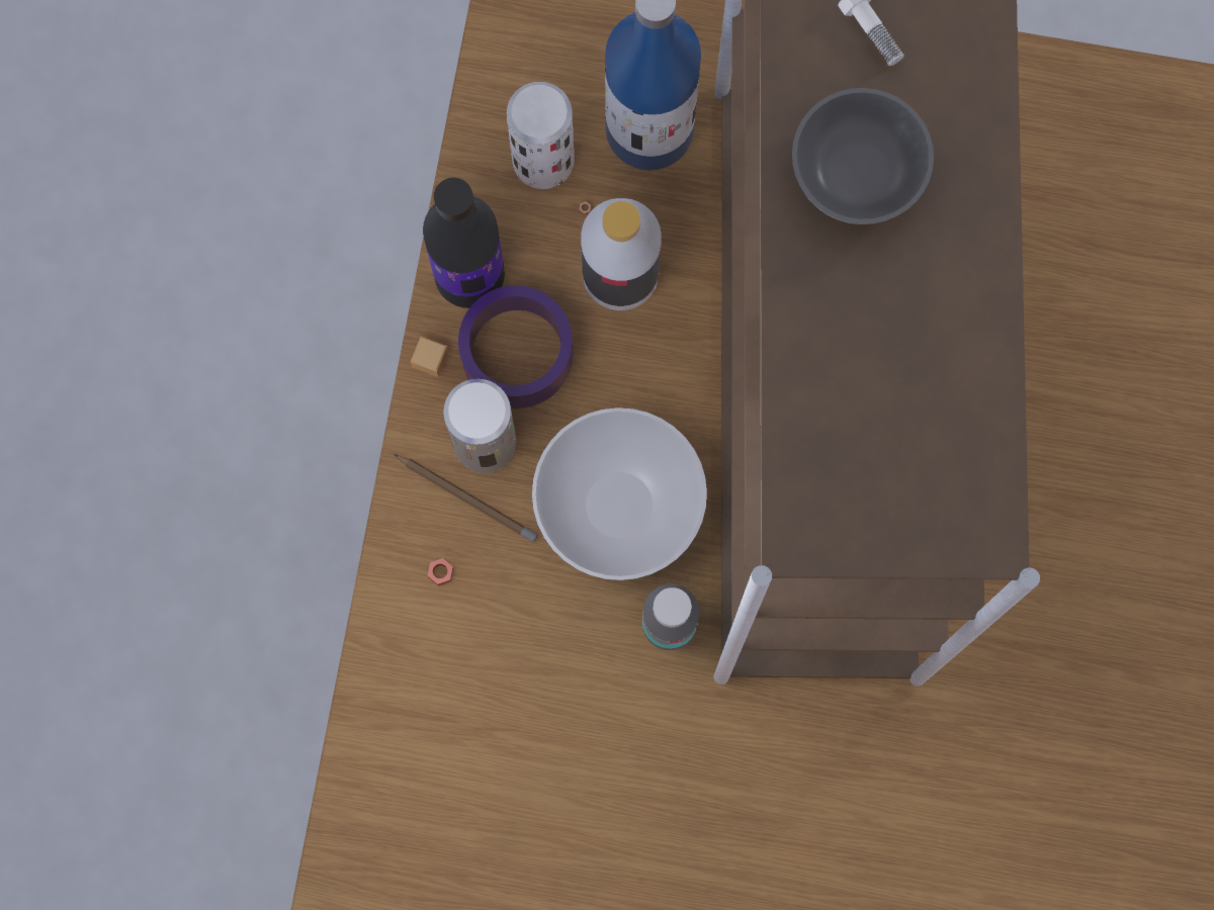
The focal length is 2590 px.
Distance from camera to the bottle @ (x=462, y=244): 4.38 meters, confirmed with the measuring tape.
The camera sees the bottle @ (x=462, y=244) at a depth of 4.38 meters.
